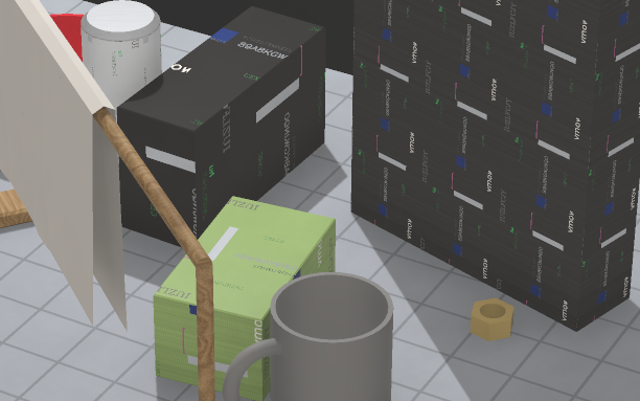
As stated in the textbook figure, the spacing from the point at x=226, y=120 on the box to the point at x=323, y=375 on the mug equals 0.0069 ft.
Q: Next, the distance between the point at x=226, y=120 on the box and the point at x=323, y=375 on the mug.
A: I think there's been a mix-up: it looks like 0.8 ft, not 0.0069 ft.
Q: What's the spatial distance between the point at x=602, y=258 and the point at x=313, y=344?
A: 0.8 ft
